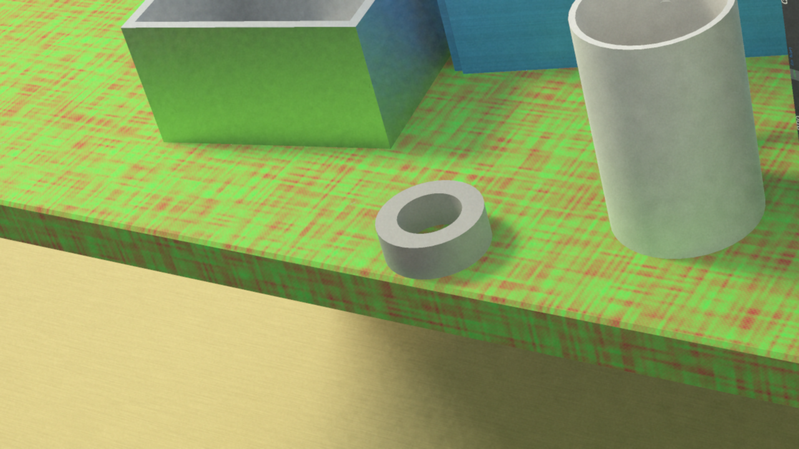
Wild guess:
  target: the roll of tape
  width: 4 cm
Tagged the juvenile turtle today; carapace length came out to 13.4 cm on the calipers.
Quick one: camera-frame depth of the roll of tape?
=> Approximately 81.1 cm
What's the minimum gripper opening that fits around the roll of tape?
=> Approximately 5.2 cm
